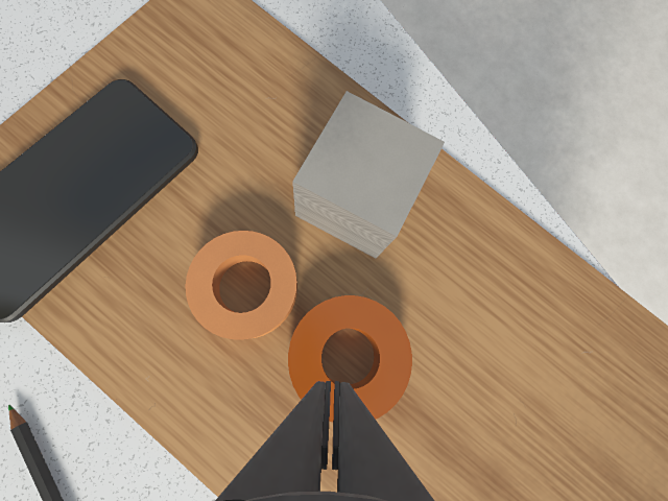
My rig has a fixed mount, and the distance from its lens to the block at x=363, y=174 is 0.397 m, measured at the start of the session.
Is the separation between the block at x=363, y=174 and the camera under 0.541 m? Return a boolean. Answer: true
